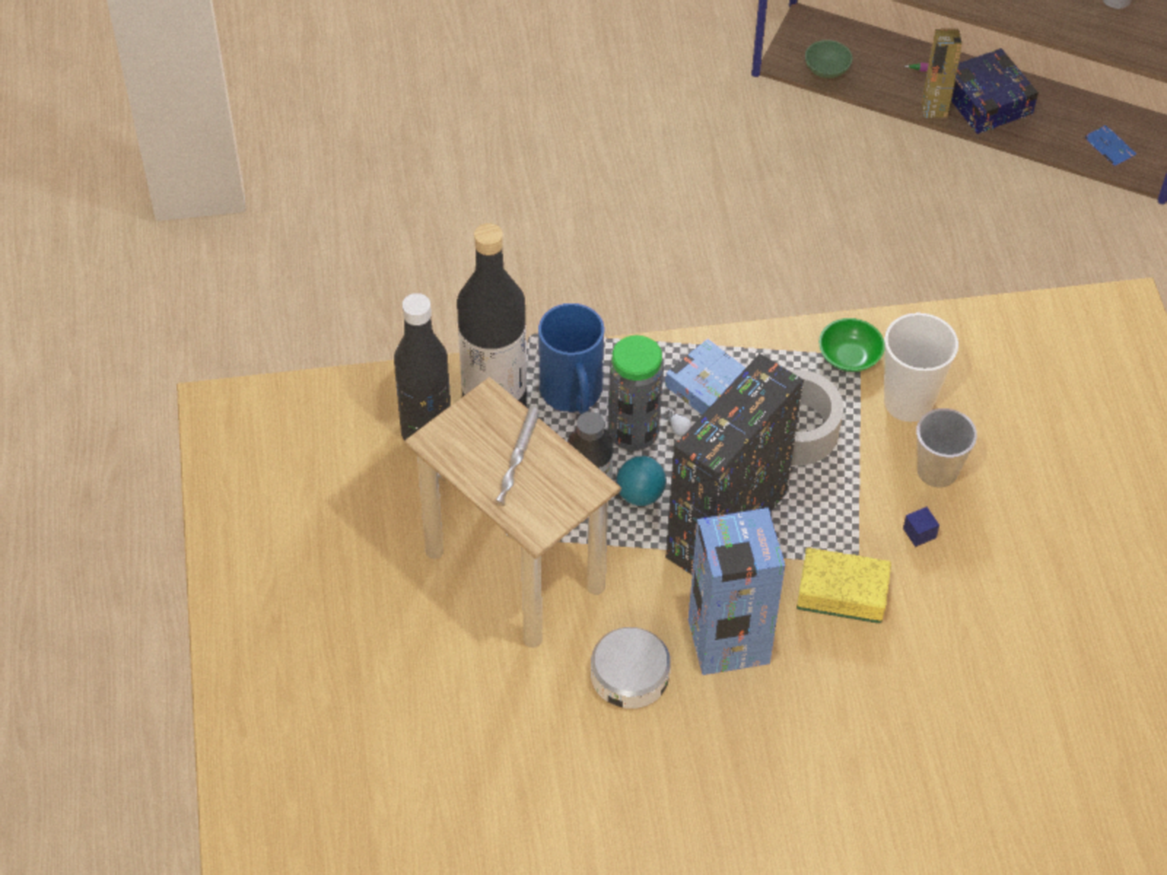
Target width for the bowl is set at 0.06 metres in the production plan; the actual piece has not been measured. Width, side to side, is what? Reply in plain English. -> 0.08 metres
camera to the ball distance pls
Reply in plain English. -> It's 2.49 metres away.
